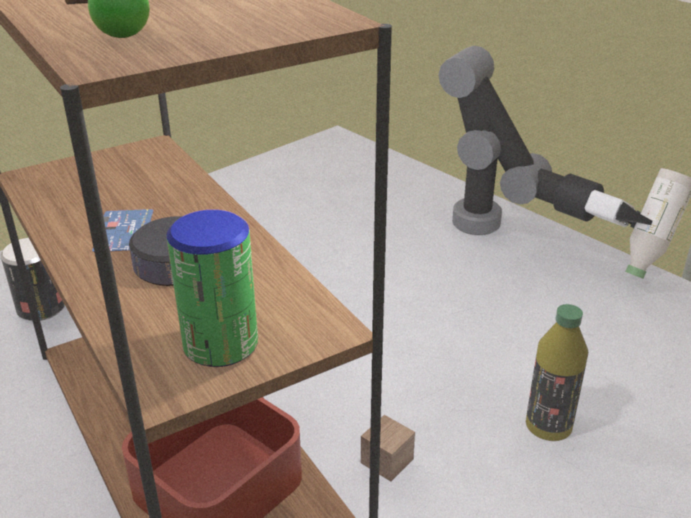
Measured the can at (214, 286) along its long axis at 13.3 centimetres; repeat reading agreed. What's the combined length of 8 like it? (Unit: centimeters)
106.4 centimetres.
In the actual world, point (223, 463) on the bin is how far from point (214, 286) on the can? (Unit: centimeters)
39.7 centimetres.
